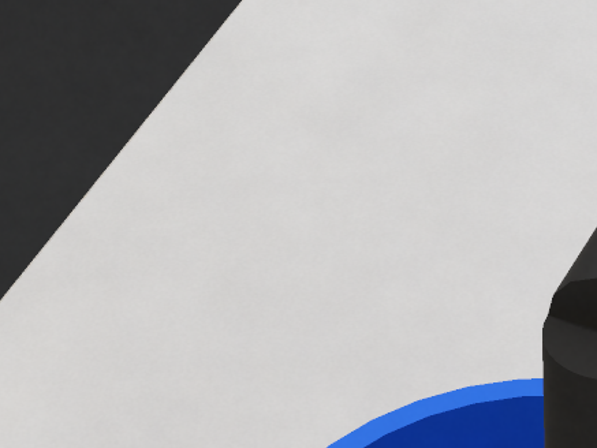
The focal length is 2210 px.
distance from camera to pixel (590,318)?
143 mm
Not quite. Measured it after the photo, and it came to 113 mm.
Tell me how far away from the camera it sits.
113 mm
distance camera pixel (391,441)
203 mm
